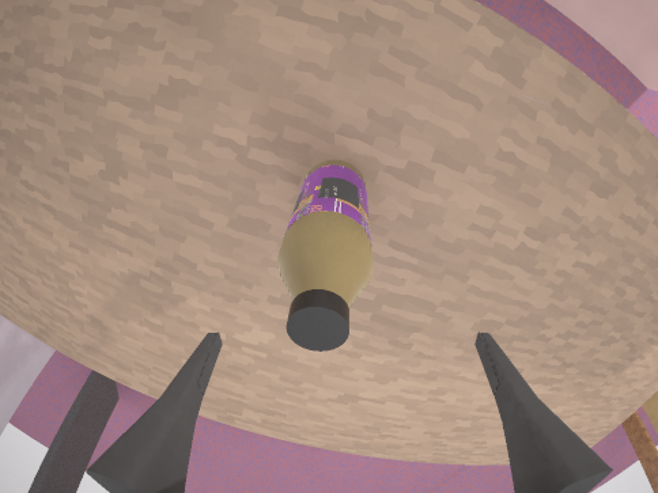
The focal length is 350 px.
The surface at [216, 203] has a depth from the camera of 12.9 inches.
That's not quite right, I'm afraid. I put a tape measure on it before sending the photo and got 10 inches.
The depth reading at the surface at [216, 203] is 10 inches.
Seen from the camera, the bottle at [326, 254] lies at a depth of 5.6 inches.
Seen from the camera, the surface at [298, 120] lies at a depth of 8.6 inches.
